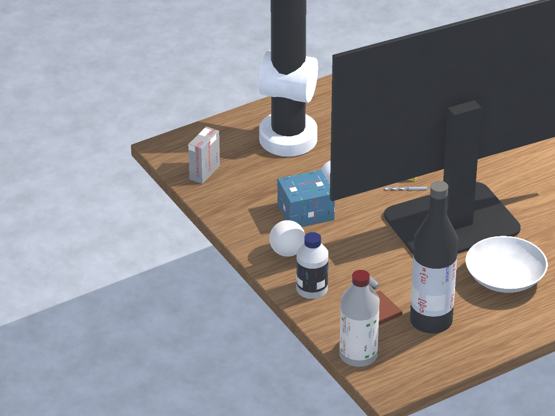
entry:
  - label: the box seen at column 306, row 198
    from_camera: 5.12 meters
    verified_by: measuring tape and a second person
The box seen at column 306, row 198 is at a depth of 5.12 meters.
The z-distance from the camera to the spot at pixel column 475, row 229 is 5.14 meters.
